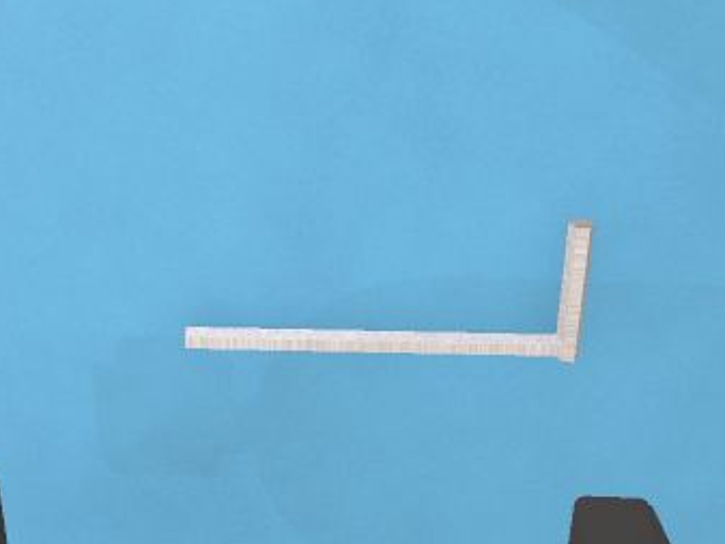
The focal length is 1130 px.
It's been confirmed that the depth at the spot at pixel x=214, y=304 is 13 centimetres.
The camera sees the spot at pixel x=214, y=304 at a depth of 13 centimetres.
